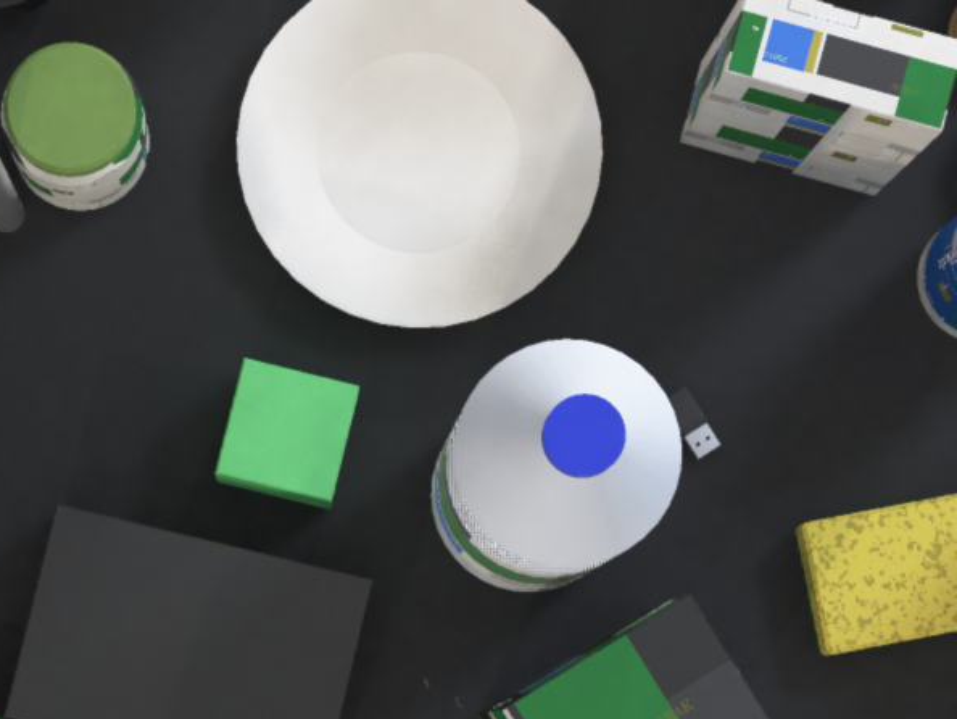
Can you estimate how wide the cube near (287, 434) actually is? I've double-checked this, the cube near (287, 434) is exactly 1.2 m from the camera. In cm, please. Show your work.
Distance = 120.0 cm (from the question)
Endpoints: (229, 419), (344, 447)
Span in the image = √((344 - 229)² + (447 - 419)²) = 118 px
Focal length ≈ 3610 px
Physical span = distance · span in the image / focal length = 120.0 · 118 / 3610 = 3.9 cm
